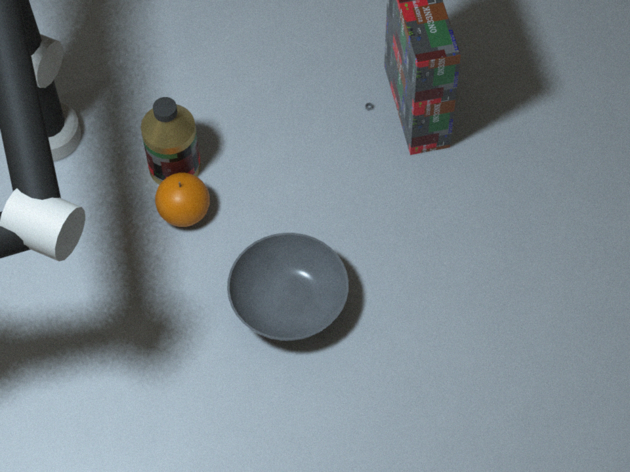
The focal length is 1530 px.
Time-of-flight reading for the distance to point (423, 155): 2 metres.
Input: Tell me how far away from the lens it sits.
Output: 2 metres.
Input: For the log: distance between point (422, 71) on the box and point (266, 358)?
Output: 0.4 metres.
